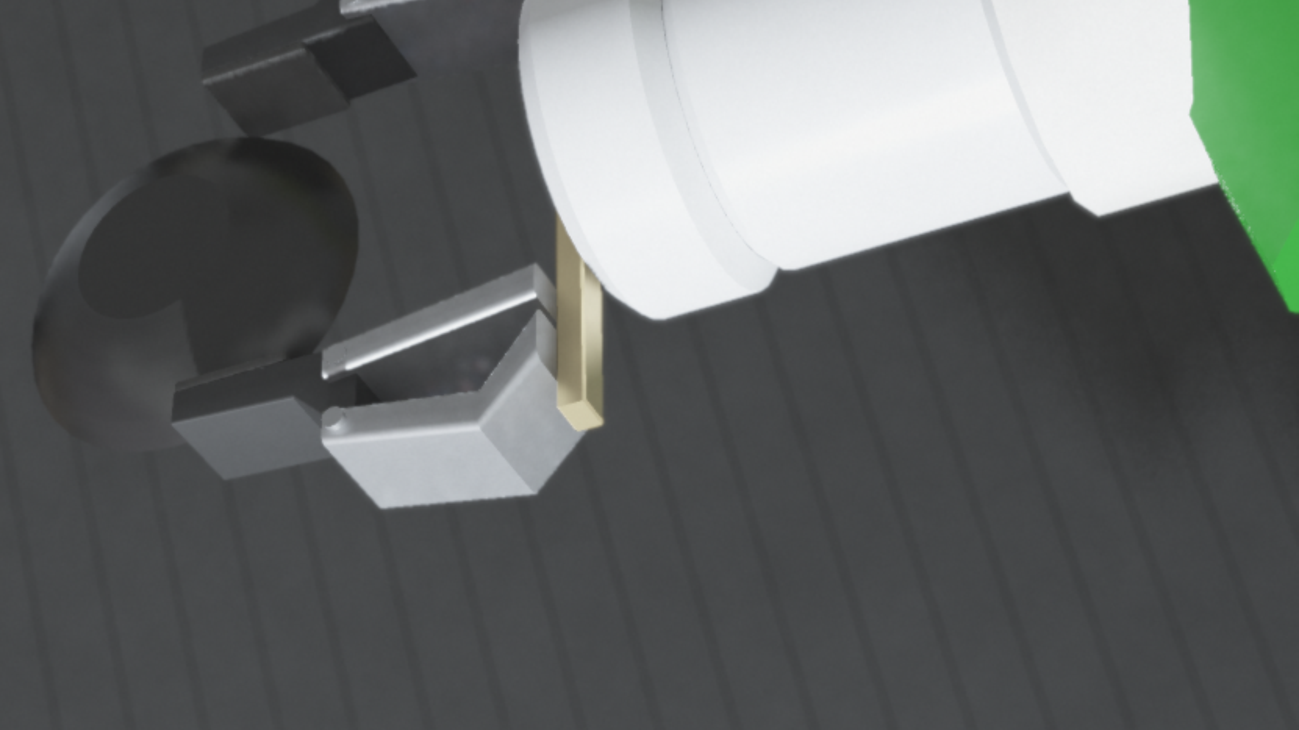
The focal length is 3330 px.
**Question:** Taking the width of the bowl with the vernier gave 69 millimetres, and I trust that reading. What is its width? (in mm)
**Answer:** Based on your figure, 69 millimetres.

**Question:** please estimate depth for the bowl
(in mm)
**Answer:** 608 millimetres from the camera.

